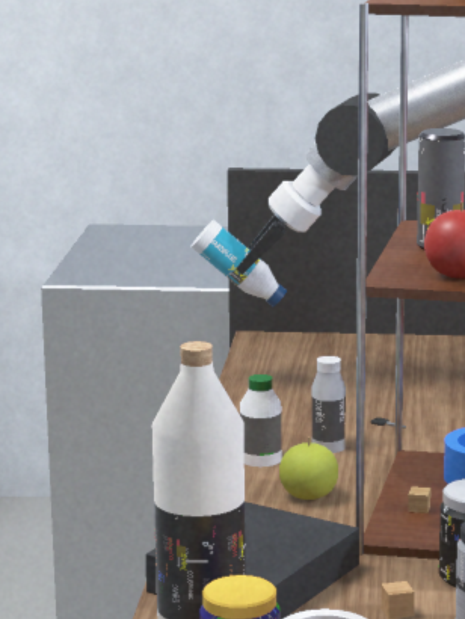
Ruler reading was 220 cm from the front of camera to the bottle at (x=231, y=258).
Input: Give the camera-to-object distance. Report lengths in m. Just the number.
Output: 2.2
